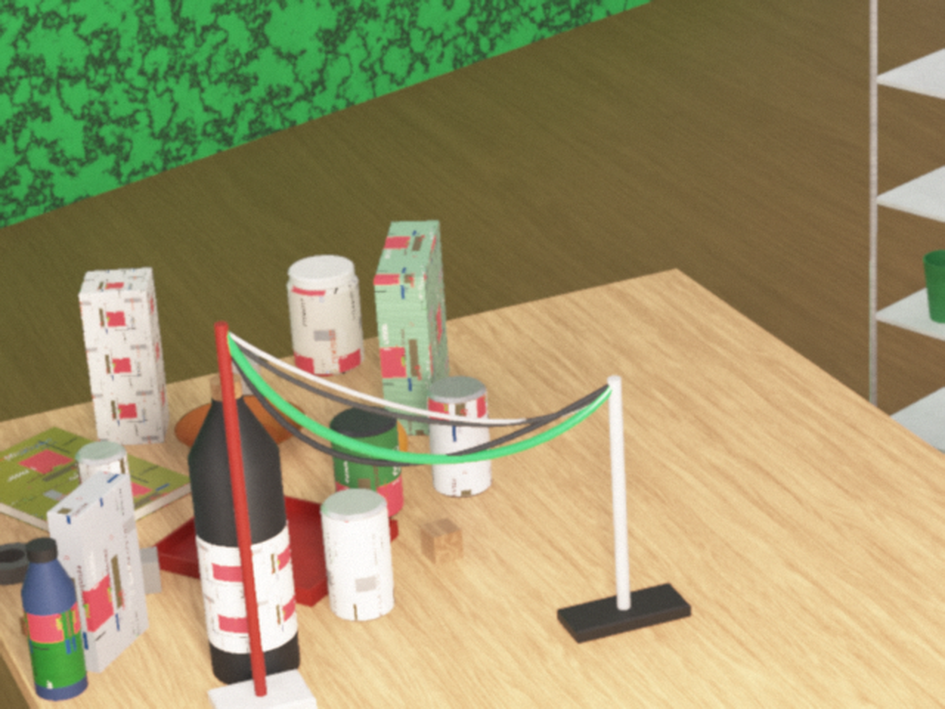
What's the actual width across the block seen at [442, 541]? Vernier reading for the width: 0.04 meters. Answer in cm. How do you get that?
Real span ≈ 4.0 cm (as stated)
Answer: 4.0 cm
